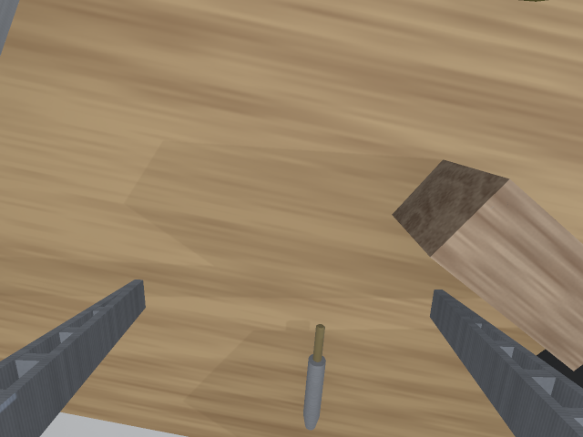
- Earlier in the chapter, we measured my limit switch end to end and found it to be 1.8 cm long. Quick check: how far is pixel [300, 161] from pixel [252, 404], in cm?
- 12.2 cm.
